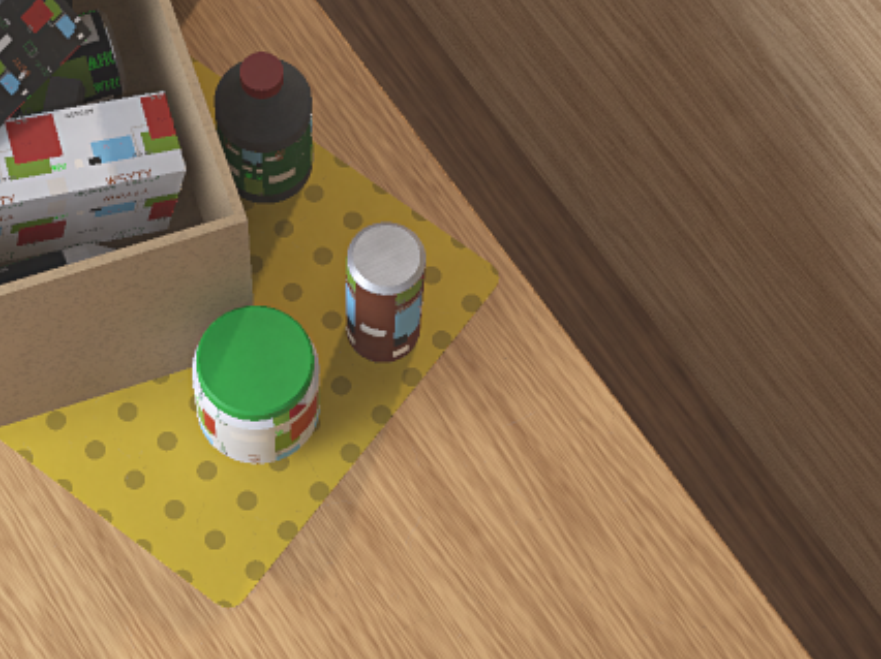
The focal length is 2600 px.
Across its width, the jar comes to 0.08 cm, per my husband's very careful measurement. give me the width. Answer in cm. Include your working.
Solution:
0.08 cm can't be right, so I'll go by the picture.
Distance from the camera: about 174.5 cm
Endpoints: (195, 385), (319, 385)
Size in the image = 319 - 195 = 124 px
Actual size = distance from the camera * size in the image / focal length = 174.5 * 124 / 2600 = 8.3 cm
